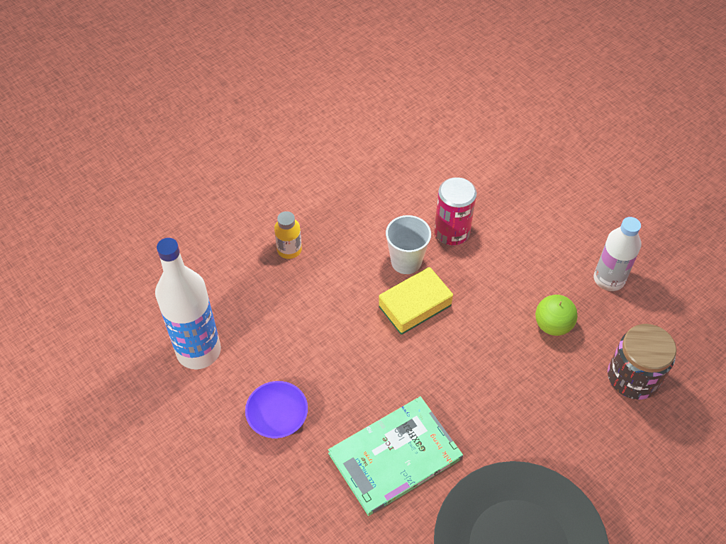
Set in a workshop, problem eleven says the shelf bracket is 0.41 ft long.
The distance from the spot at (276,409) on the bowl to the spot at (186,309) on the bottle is 0.8 ft.
